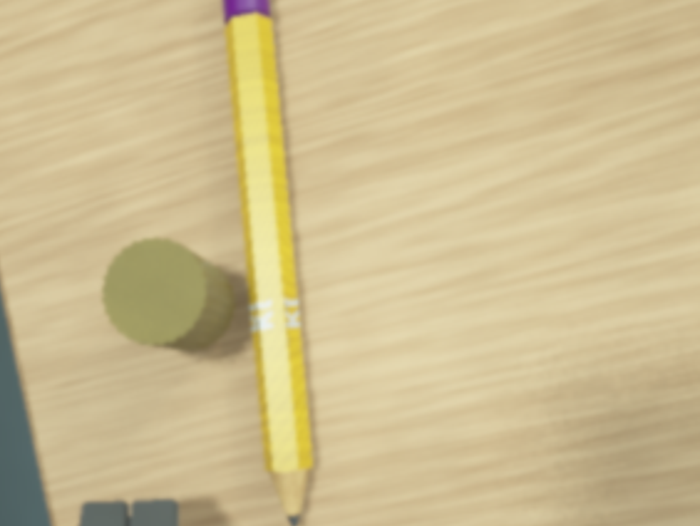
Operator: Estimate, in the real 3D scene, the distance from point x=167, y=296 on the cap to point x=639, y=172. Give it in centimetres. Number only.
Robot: 9.4
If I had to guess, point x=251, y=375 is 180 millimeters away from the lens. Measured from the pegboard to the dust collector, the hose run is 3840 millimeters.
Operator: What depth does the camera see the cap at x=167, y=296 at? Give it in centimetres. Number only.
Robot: 16.3
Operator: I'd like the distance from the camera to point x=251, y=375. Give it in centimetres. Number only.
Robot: 18.9
